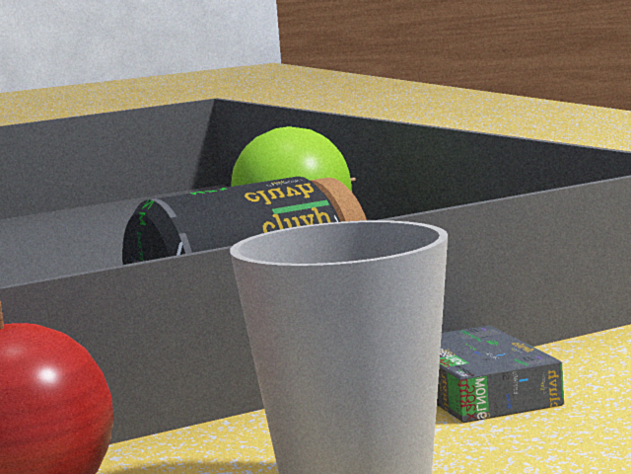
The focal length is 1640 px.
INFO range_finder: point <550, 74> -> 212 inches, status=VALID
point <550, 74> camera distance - 212 inches.
